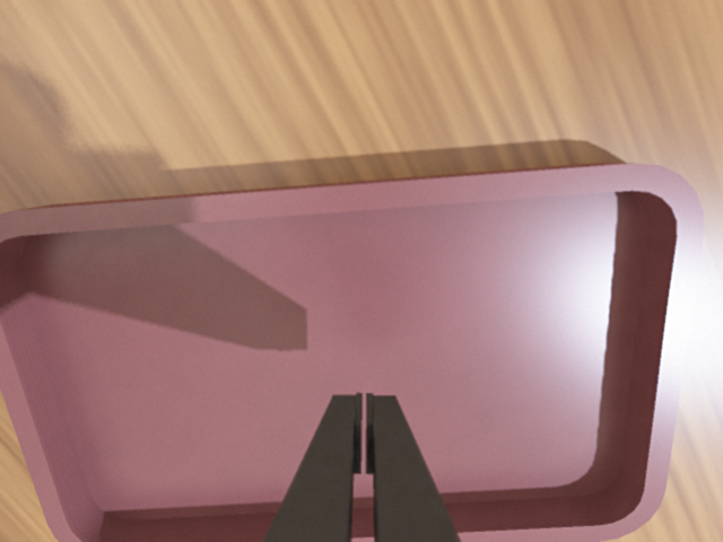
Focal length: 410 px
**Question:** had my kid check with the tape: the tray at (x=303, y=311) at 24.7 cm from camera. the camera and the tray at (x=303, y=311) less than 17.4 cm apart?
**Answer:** No.

